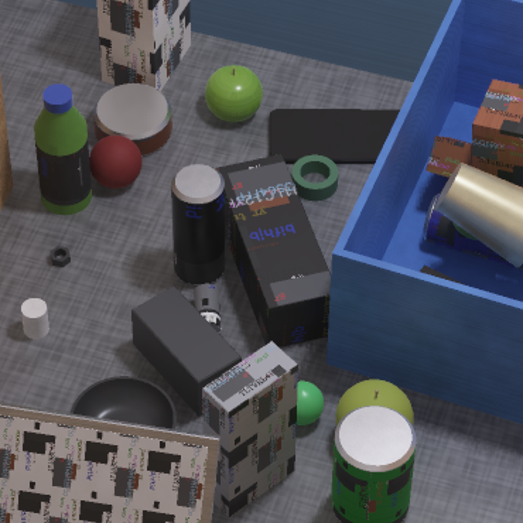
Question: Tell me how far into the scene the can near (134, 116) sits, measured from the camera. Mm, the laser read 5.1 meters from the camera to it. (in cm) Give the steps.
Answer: Depth = 510.0 cm (your figure)
There's nothing to calculate: the depth is 510.0 cm.
